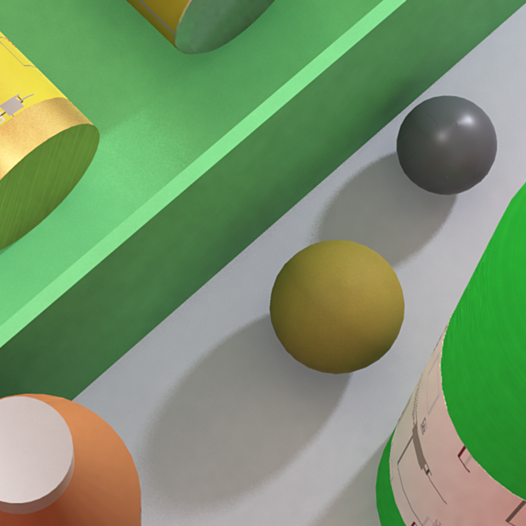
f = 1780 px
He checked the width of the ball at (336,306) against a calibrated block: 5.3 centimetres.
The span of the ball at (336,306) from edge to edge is 5.3 centimetres.
